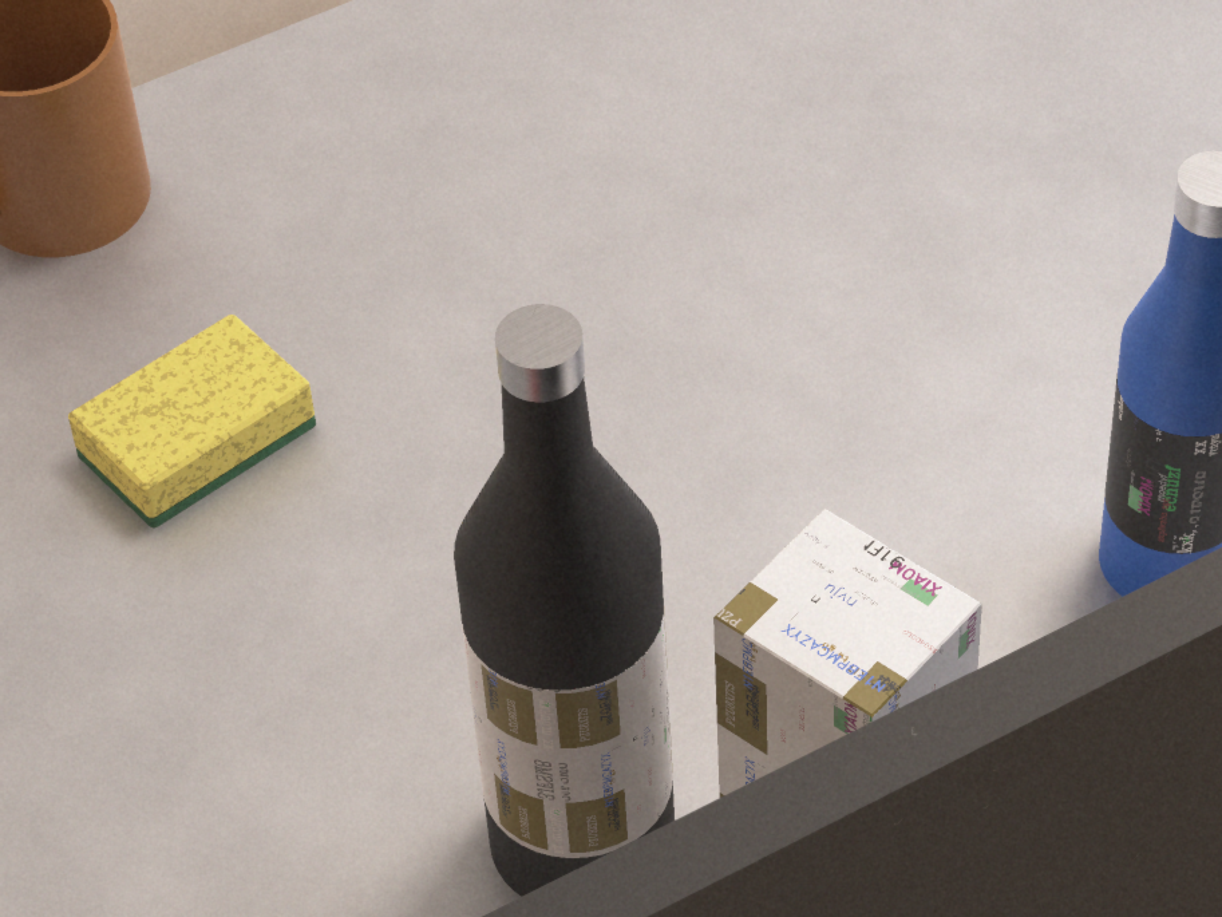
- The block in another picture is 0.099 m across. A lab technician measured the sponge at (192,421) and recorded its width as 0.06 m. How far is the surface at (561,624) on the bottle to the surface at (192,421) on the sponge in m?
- Approx. 0.32 m
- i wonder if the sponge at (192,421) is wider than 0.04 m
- Yes
